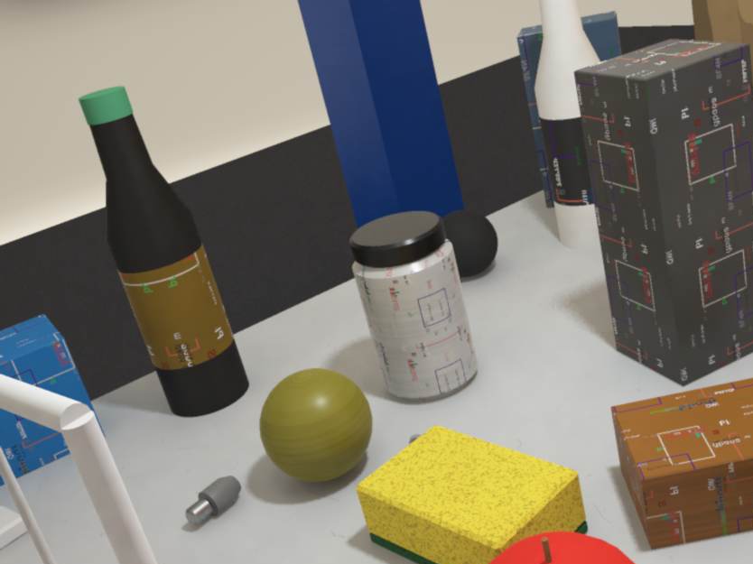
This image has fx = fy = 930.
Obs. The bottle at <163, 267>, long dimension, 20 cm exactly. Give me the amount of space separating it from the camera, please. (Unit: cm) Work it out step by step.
Actual size ≈ 20.0 cm, as given
Edge pixels: (102, 90), (212, 412)
Size in pixels = √((212 − 102)² + (412 − 90)²) = 340 px
Depth = focal length × actual size ÷ size in pixels = 930 × 20.0 ÷ 340 = 54.7 cm
